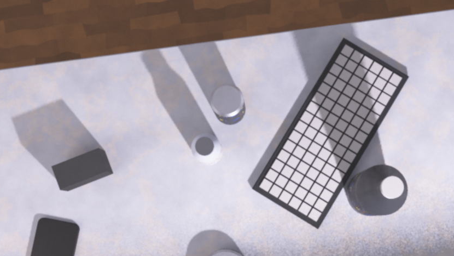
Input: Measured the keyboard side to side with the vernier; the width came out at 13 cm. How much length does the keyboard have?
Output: approximately 30 cm
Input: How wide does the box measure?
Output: approximately 5 cm
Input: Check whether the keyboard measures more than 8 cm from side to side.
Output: yes
